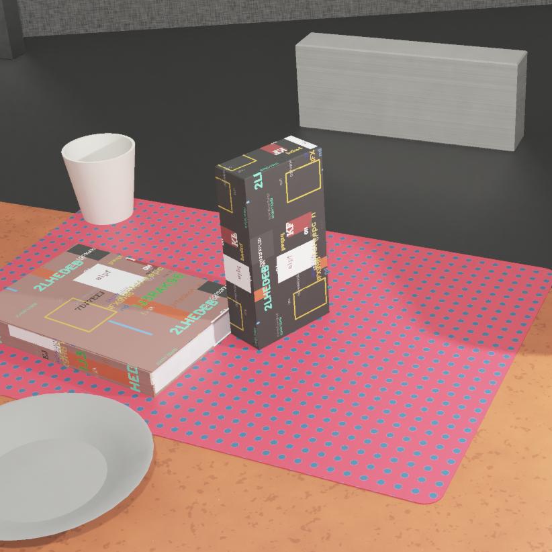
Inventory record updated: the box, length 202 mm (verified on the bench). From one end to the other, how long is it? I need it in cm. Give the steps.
Physical size ~ 20.2 cm (from the question)
No estimate is needed, so the answer is 20.2 cm.
